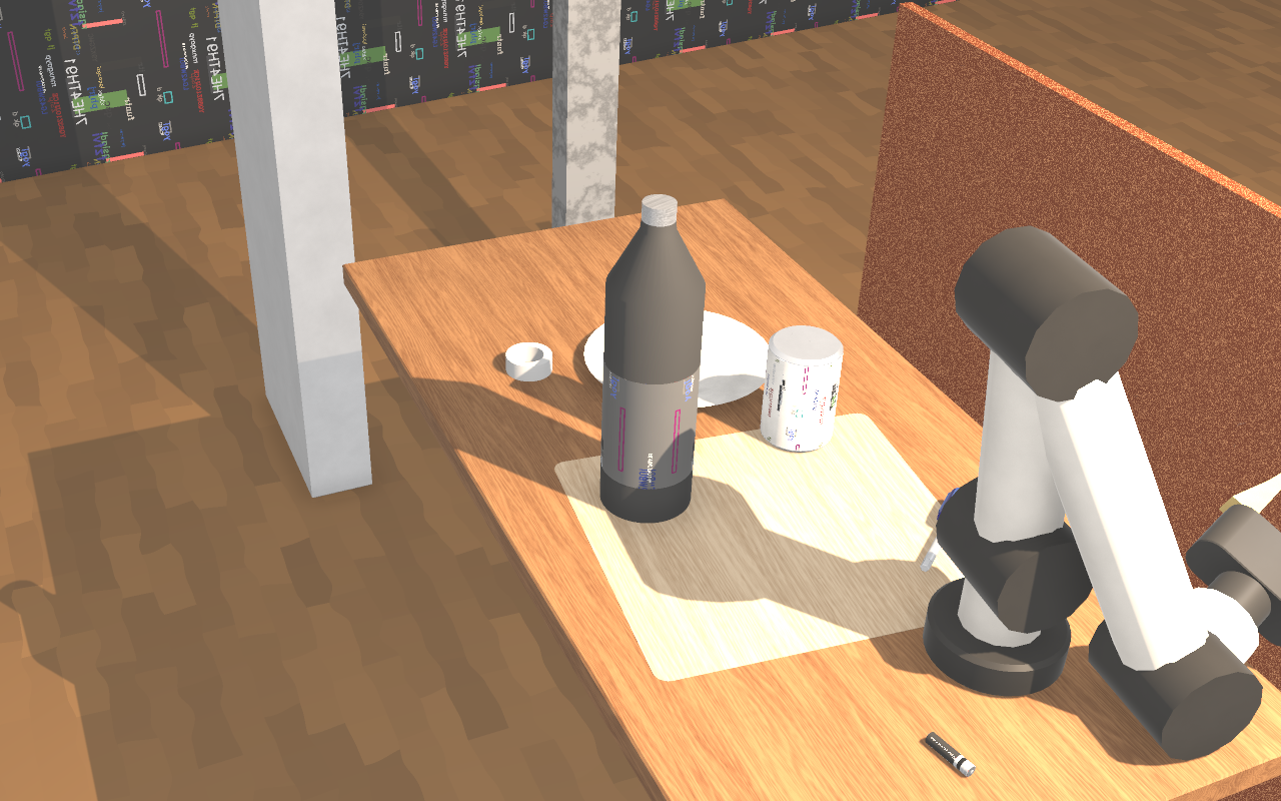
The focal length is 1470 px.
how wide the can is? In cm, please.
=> 7 cm
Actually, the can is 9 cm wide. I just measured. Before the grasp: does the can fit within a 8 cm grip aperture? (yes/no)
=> No
